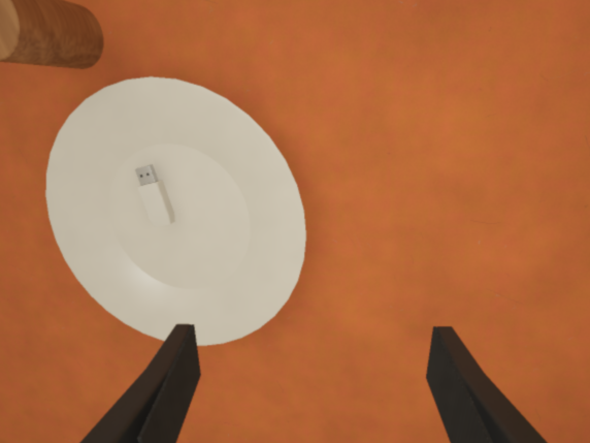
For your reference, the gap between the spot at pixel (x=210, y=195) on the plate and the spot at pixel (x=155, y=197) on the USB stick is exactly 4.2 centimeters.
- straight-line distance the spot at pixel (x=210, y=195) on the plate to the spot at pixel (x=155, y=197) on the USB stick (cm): 4.2
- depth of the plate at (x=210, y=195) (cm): 28.8
